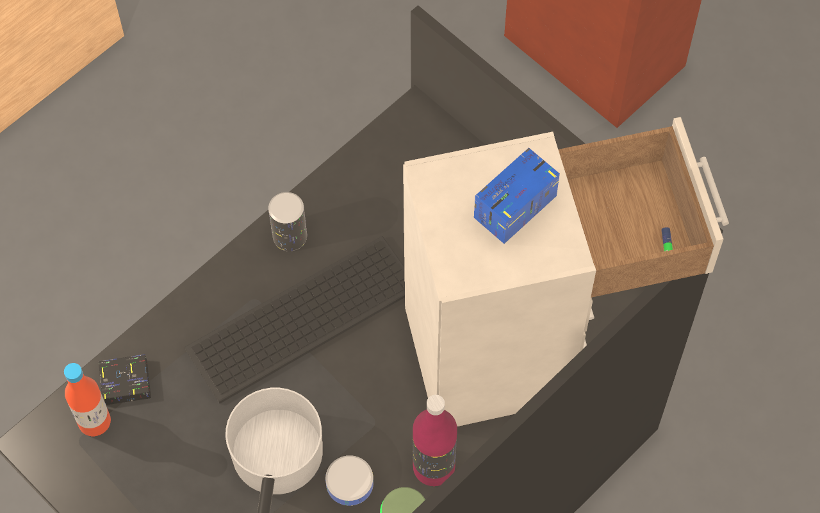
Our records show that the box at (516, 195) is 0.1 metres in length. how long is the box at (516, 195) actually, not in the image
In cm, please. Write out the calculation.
Real size = 10.0 cm (from the question)
Answer: 10.0 cm
